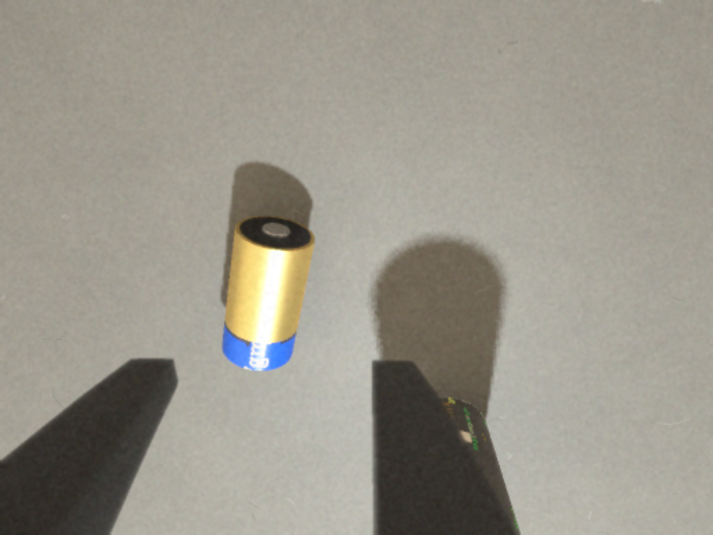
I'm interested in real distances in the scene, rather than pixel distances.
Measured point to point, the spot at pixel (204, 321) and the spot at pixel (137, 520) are 16.8 cm apart.
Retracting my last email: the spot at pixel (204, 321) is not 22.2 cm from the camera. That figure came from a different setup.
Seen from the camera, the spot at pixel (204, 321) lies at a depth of 24.2 cm.
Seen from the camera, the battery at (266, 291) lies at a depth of 19.6 cm.
